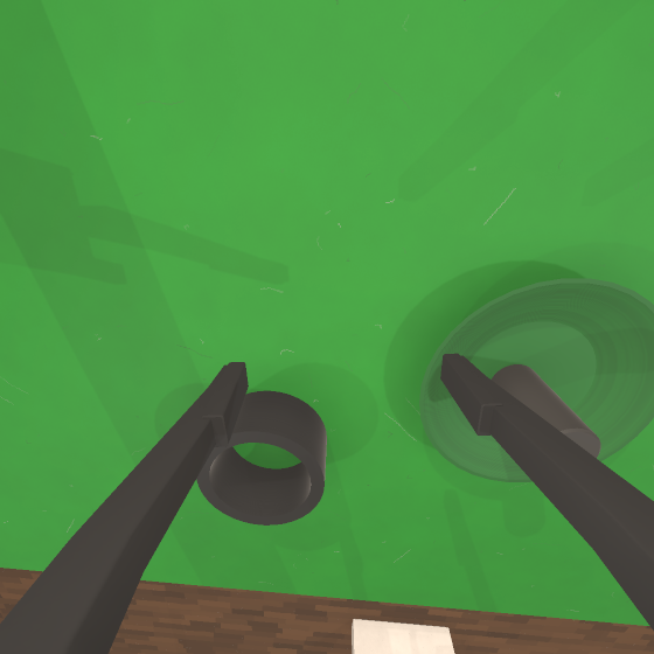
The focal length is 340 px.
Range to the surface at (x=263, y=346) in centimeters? 26.3 centimeters
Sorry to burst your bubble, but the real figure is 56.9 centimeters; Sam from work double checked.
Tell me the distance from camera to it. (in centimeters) 56.9 centimeters
